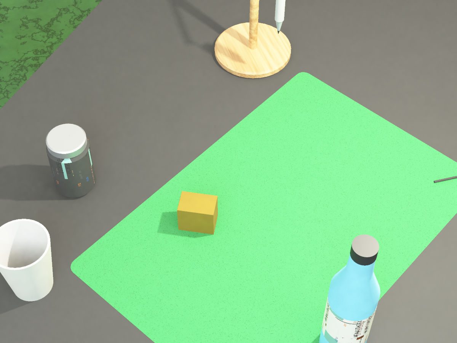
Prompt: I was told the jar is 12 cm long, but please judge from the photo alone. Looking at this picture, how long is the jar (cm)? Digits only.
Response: 11.4

